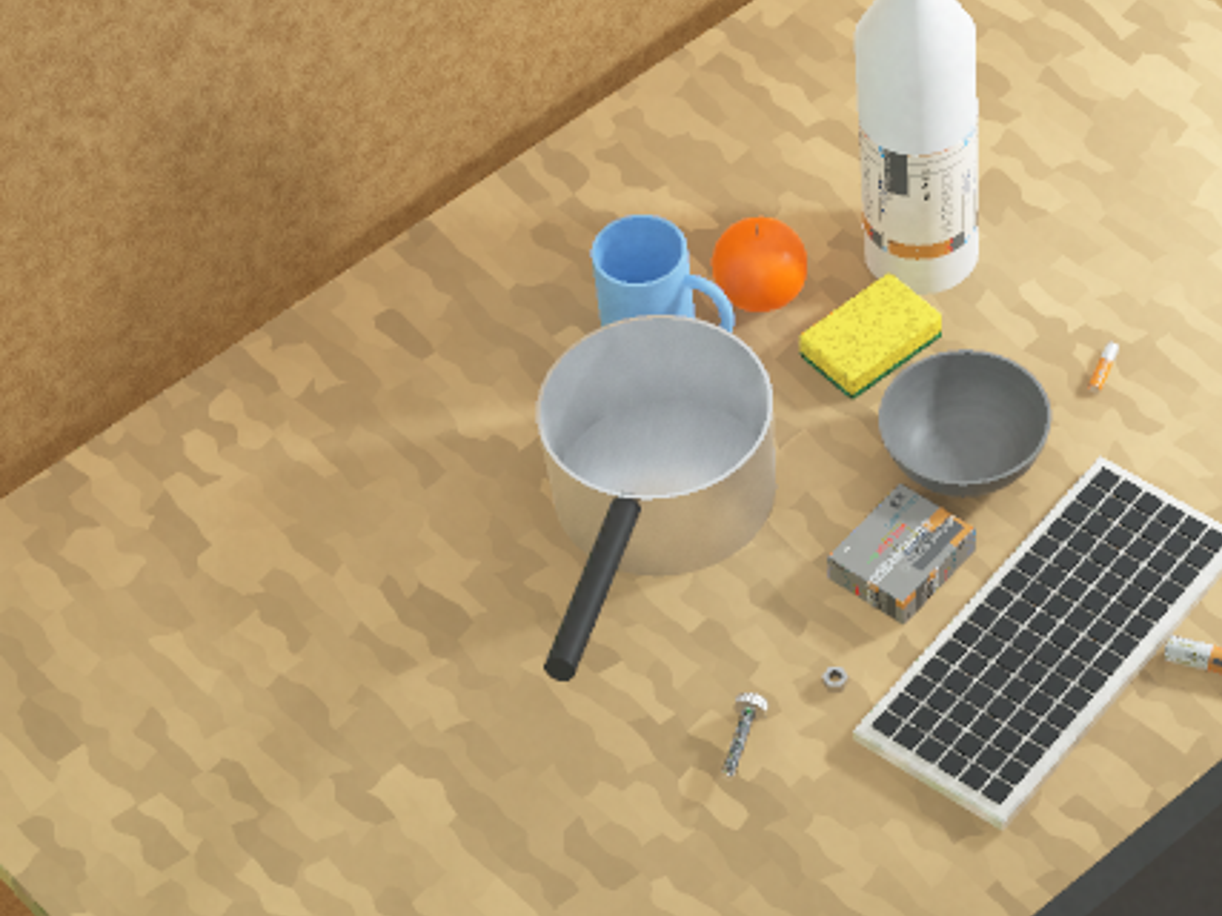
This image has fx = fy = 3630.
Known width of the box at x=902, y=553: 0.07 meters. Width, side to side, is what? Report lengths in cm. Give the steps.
Physical size: about 7.0 cm (as stated)
So the width is 7.0 cm.
